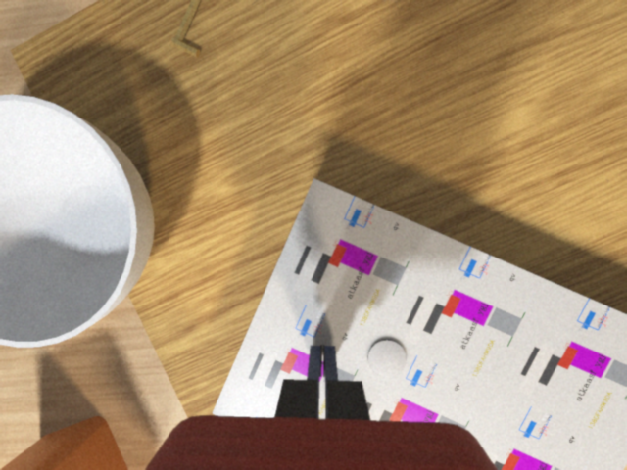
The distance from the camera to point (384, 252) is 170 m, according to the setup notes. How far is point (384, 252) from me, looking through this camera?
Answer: Roughly 170 mm. The 170 m figure must have the wrong number or unit.
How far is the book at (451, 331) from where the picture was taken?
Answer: About 171 mm
